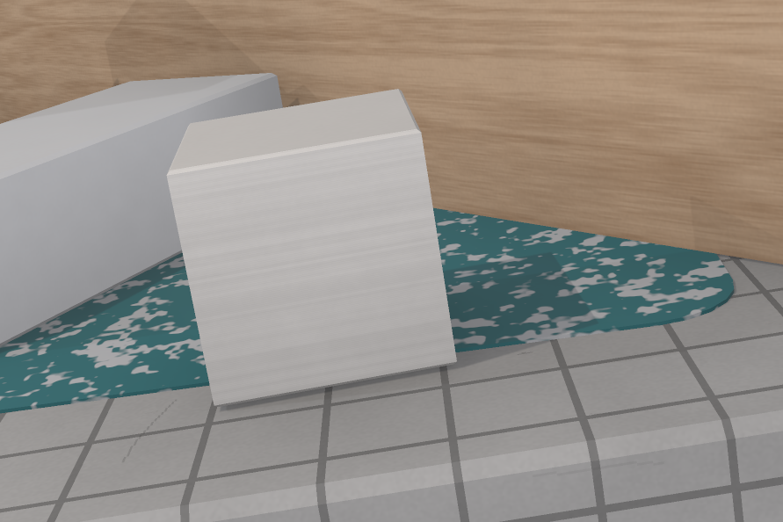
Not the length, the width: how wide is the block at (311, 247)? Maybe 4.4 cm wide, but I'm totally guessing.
roughly 3.8 cm
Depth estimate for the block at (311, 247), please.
roughly 19.5 cm
